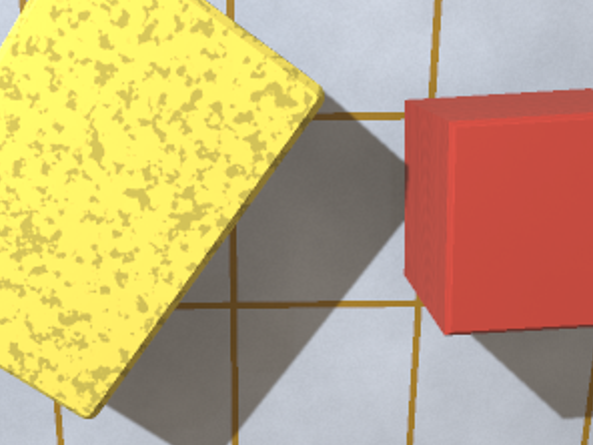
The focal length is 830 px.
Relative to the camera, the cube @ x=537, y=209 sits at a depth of 7.5 inches.
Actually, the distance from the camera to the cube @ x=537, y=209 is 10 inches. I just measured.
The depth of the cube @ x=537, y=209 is 10 inches.
